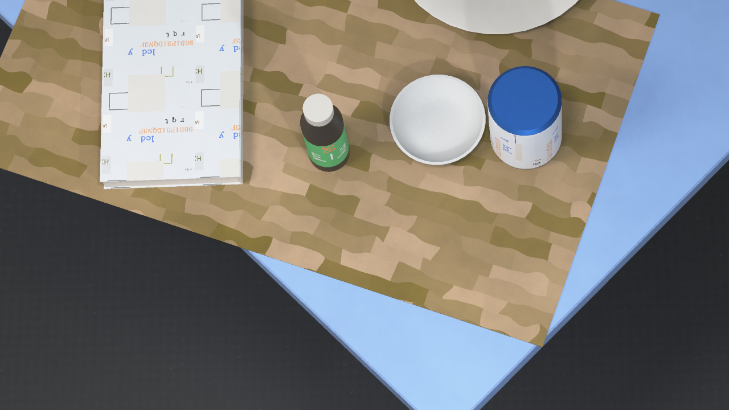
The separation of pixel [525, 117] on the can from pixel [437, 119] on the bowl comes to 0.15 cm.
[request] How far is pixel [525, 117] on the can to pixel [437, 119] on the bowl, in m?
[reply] About 0.15 meters, going by the photo. Is 0.15 cm a typo?
